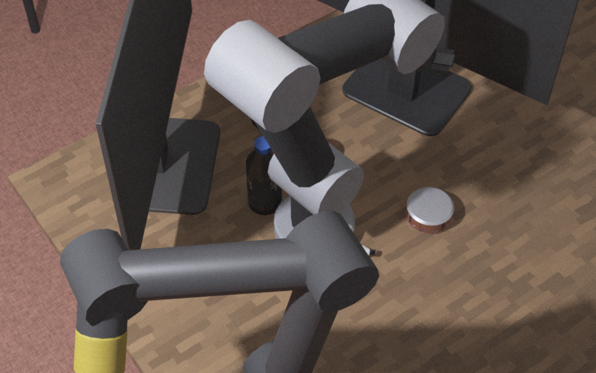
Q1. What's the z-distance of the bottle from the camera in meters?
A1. Around 1.84 m.

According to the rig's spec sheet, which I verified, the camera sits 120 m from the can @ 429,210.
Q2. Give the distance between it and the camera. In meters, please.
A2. About 1.88 m, going by the photo. Is 120 m a typo?

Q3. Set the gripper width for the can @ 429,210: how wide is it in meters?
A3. It's about 0.08 m across.

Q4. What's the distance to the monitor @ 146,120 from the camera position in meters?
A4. Roughly 1.71 m from the viewpoint.

